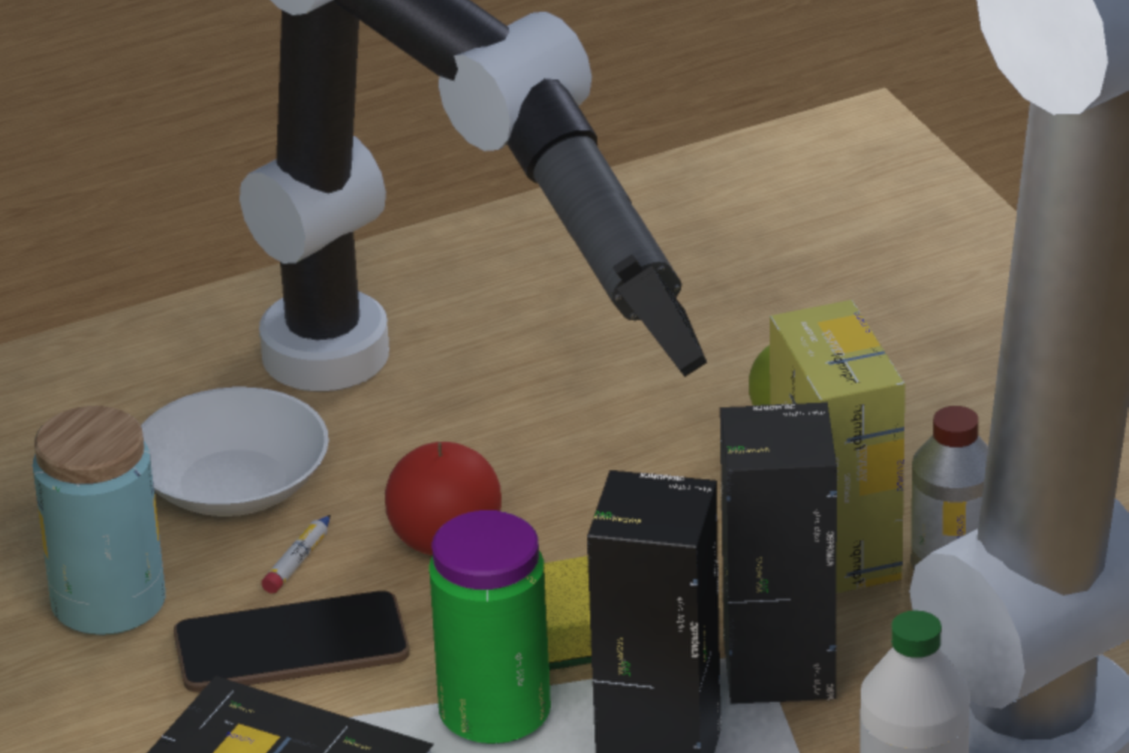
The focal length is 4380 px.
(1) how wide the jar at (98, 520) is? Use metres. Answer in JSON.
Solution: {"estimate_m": 0.08}
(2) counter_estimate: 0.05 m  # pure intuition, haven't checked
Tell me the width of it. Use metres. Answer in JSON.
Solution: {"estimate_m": 0.08}
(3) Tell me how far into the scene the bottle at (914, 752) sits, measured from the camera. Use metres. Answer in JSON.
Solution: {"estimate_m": 2.66}
